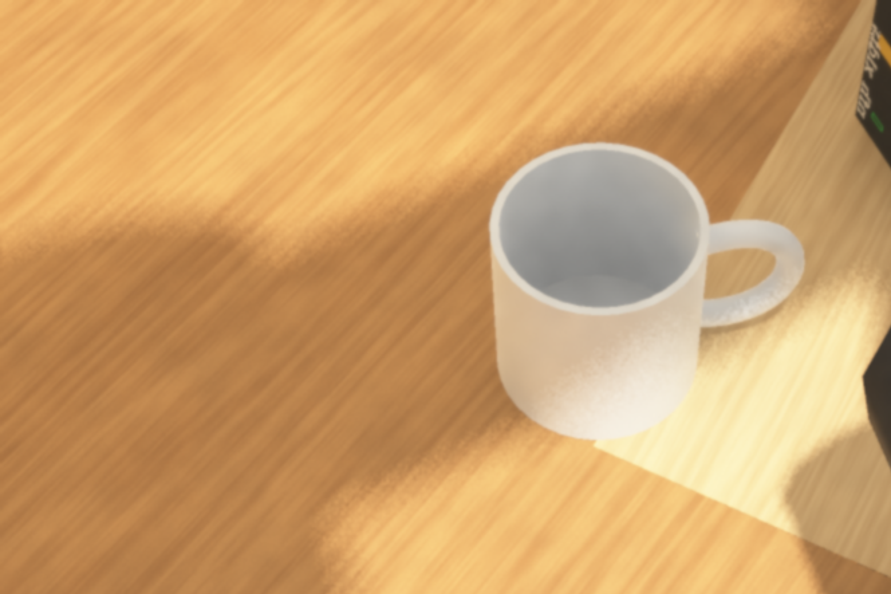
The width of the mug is 10.1 cm.
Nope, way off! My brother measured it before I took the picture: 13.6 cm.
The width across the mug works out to 13.6 cm.
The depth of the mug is 93.3 cm.
